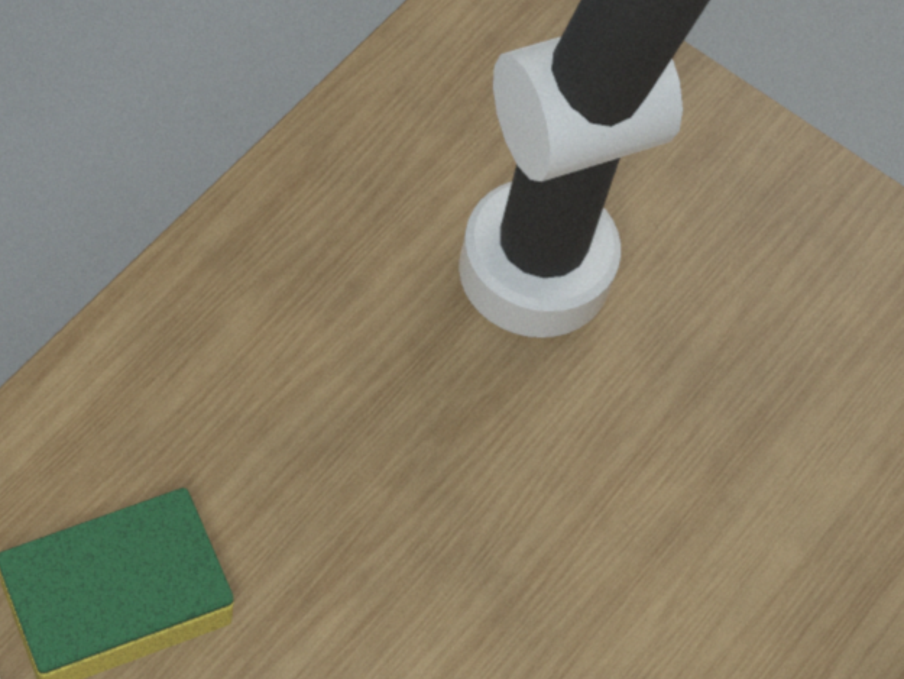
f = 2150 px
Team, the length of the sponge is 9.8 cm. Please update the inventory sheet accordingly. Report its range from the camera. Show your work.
Real size ≈ 9.8 cm (from the question)
Edge pixels: (16, 624), (214, 551)
Apparent size = √((214 − 16)² + (624 − 551)²) = 211 px
Depth = focal length × real size ÷ apparent size = 2150 × 9.8 ÷ 211 = 99.9 cm
